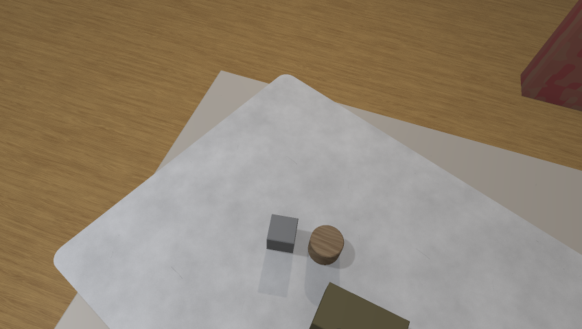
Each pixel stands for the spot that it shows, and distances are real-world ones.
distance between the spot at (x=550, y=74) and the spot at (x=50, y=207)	195 cm
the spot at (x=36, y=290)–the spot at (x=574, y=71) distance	204 cm
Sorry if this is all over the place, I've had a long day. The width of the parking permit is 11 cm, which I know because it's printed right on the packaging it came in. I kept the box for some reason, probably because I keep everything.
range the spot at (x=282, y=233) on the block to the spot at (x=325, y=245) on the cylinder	5 cm
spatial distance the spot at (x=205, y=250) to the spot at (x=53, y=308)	84 cm
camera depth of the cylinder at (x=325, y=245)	43 cm
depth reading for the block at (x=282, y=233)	43 cm
